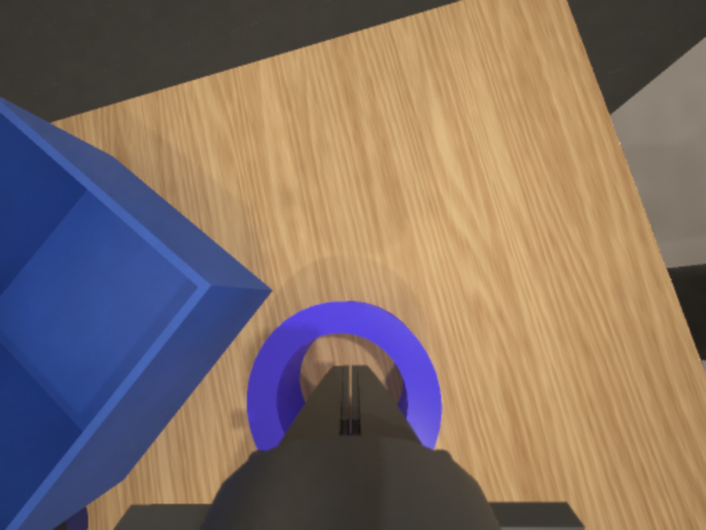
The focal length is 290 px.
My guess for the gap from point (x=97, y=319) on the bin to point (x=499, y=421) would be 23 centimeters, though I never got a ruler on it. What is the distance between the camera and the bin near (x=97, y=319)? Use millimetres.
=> The depth is 239mm.
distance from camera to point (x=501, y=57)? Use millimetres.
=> 231mm or so.
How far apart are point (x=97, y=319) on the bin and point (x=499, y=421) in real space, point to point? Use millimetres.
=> About 318mm.
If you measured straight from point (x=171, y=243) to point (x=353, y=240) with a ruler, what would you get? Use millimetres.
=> About 120mm apart.
